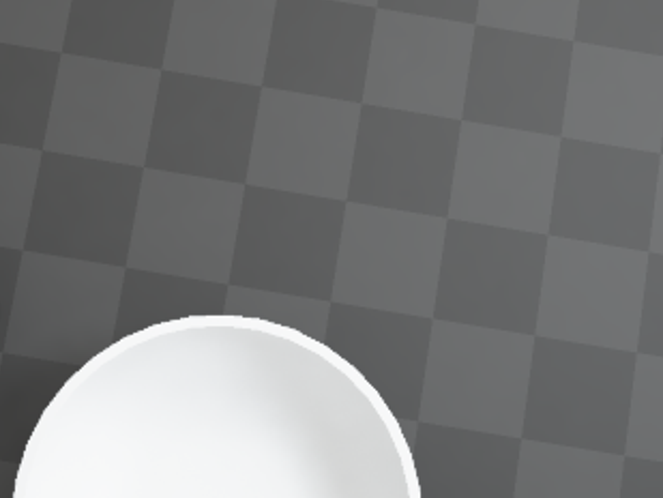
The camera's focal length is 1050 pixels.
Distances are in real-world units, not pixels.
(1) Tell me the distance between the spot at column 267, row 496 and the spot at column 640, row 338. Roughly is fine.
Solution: 13 centimetres.
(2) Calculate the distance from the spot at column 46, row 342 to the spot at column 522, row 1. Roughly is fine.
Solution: 19 centimetres.
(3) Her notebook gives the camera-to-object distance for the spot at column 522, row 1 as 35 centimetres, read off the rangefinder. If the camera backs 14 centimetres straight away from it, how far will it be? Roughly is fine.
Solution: 49 centimetres.
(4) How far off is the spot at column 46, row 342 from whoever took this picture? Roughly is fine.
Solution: 32 centimetres.
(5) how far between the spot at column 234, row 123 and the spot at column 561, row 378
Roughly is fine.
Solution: 13 centimetres.
